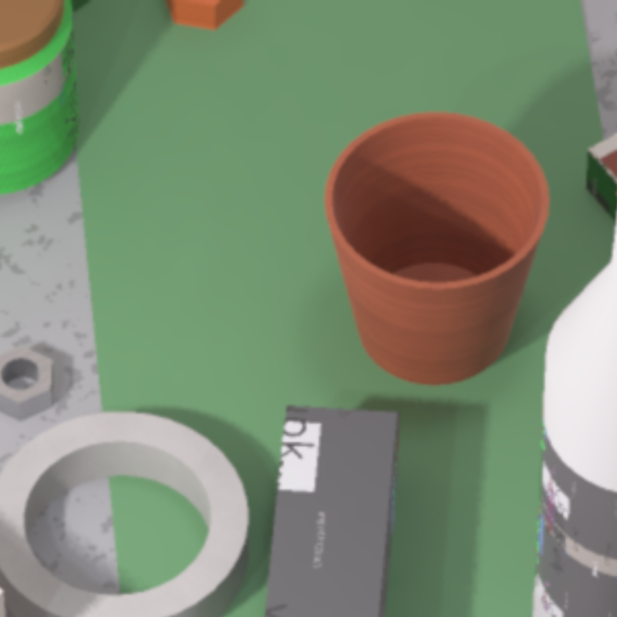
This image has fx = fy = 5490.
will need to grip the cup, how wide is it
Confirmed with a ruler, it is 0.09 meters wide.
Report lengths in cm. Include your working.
Physical span ≈ 9.0 cm (from the question)
There's nothing to calculate: the width is 9.0 cm.
